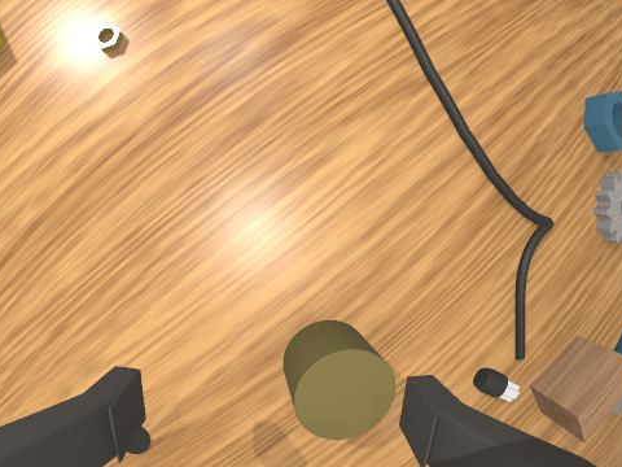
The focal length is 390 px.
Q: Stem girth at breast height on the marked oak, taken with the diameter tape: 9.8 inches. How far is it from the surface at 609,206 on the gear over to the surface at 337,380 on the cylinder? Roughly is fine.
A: Around 8 inches.
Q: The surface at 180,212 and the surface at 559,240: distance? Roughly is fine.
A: About 9 inches apart.
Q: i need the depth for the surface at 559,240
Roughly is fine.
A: 8 inches.
